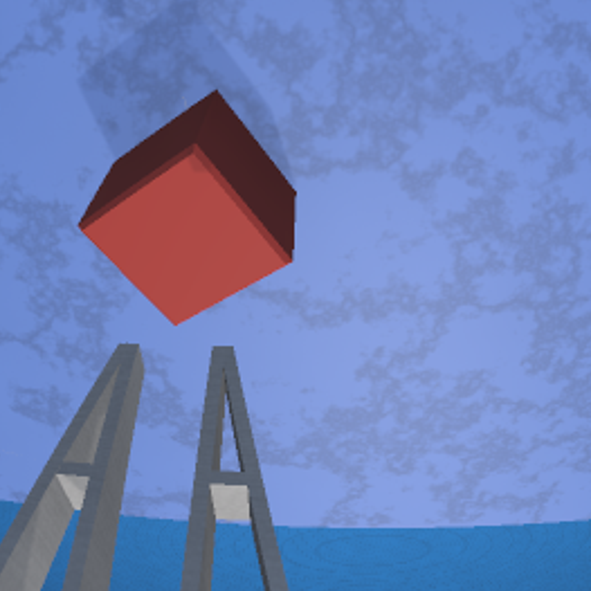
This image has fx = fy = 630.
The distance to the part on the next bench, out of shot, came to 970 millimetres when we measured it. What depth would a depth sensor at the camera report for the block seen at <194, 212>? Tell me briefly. Along the camera's viewing axis, the block seen at <194, 212> is 139 millimetres out.
